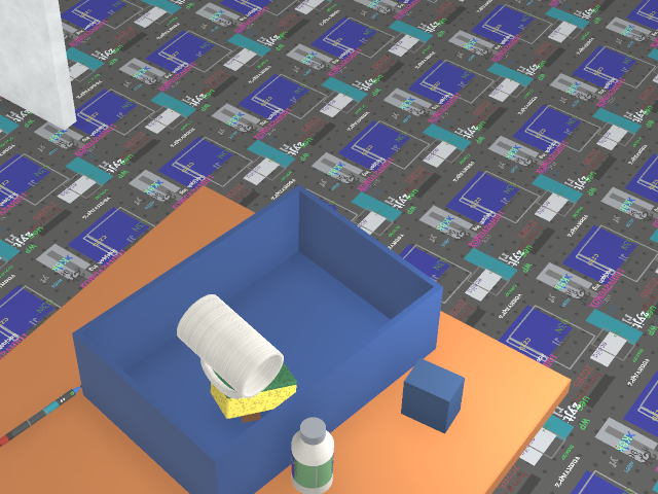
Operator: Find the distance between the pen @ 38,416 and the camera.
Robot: 1.66 metres
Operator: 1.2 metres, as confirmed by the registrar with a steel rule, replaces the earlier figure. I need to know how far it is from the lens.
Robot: 1.2 metres
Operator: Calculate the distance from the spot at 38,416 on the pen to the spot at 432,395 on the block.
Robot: 0.35 metres
